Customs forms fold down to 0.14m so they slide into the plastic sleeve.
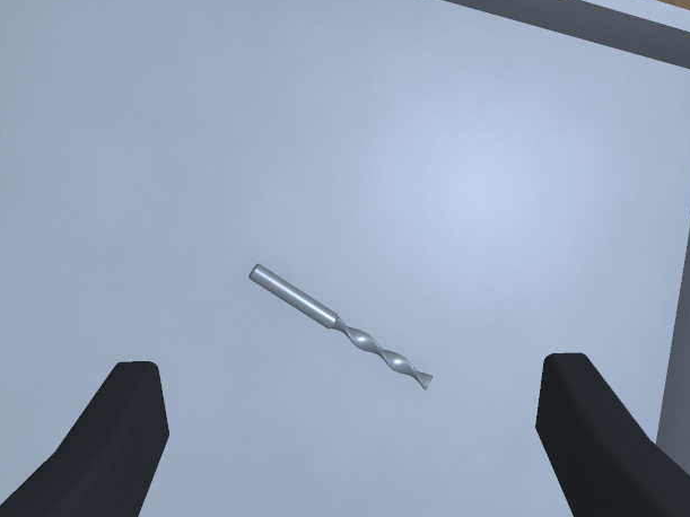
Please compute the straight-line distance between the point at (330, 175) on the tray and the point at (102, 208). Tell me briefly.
Around 0.066m.

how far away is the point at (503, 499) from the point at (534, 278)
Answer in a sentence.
It comes to 0.071m.

